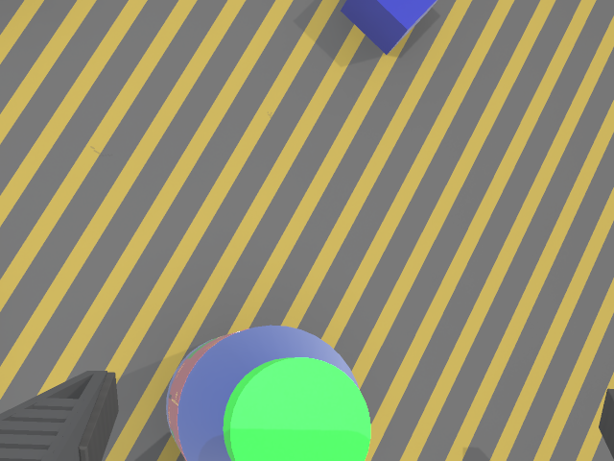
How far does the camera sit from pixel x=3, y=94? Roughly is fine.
28 centimeters
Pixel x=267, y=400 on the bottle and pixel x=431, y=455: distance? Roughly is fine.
14 centimeters
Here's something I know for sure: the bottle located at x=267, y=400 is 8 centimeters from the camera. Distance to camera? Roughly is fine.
8 centimeters
